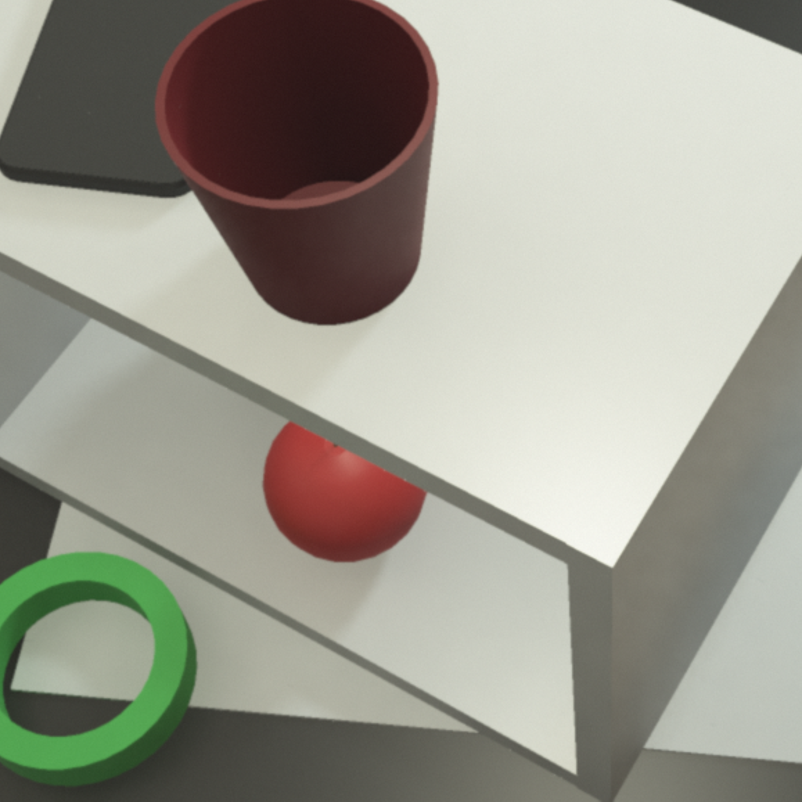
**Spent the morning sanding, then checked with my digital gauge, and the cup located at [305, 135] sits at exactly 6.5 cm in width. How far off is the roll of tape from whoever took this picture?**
63.6 cm.

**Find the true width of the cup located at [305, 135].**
6.5 cm.

